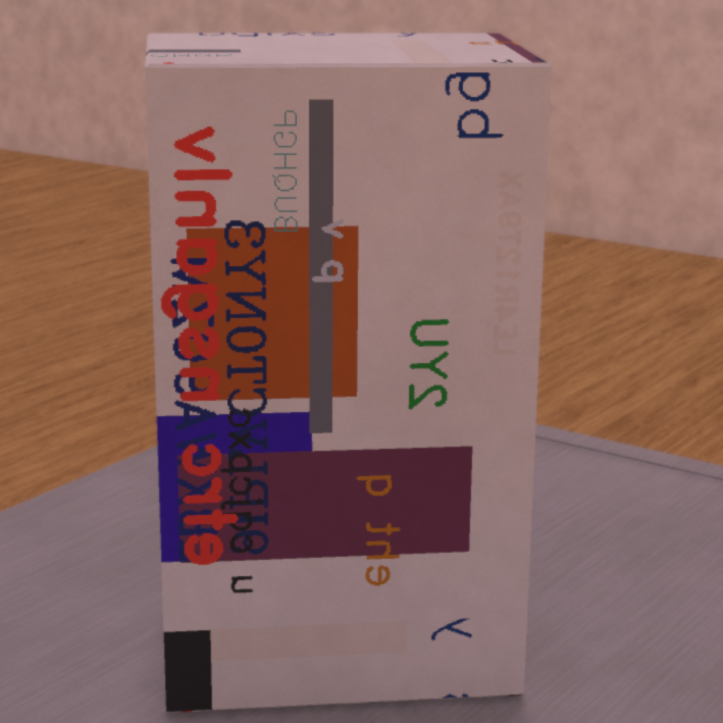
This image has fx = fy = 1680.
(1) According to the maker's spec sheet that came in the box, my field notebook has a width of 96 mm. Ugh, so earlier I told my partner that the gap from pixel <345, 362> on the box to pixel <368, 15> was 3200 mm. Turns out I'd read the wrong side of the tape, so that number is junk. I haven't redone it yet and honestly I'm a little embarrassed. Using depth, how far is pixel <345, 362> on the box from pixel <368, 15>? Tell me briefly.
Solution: Pixel <345, 362> on the box and pixel <368, 15> are 3605 mm apart.
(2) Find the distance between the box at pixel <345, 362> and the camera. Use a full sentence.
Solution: The distance from the camera to the box at pixel <345, 362> is 401 mm.
